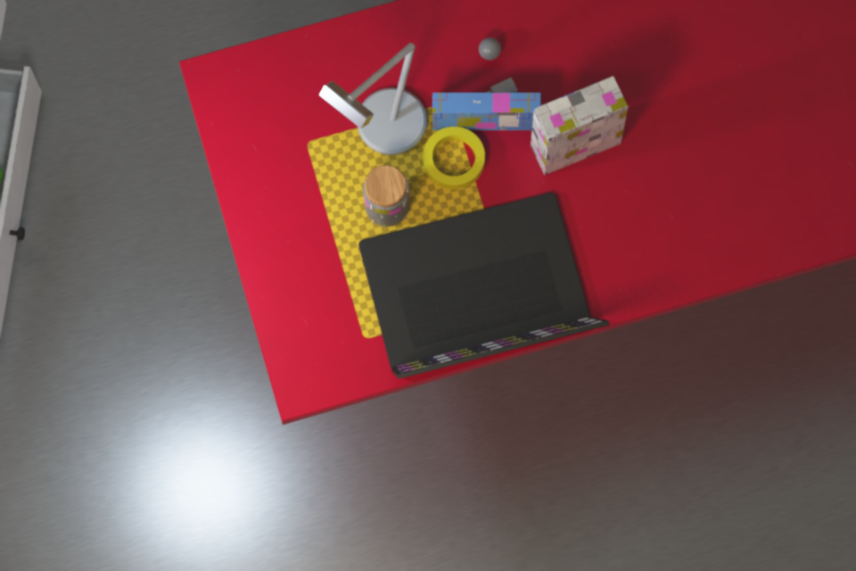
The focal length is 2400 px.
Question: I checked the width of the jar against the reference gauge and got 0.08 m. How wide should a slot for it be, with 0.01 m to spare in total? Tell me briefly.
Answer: That would be 0.09 m.

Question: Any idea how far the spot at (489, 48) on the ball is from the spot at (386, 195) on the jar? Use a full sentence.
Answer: The vector from the spot at (489, 48) on the ball to the spot at (386, 195) on the jar has a length of 0.38 m.

